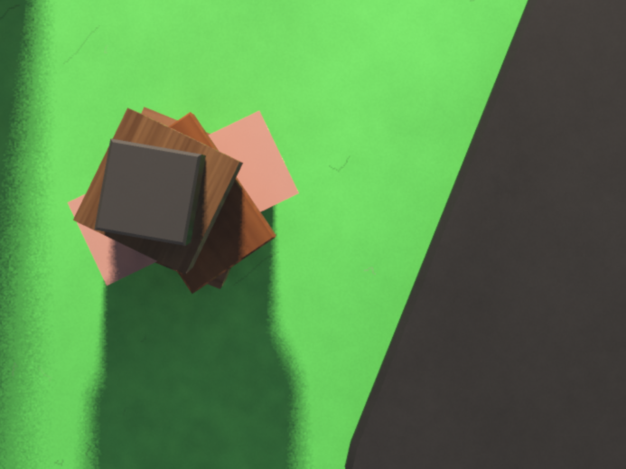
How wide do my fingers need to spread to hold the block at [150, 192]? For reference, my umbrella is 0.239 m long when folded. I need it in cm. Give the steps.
Distance ≈ 37.6 cm
Opposite edges: (102, 184), (197, 200)
Size in the image = √((197 - 102)² + (200 - 184)²) = 96 px
Focal length ≈ 1610 px
Real size = distance × size in the image / focal length = 37.6 × 96 / 1610 = 2.2 cm
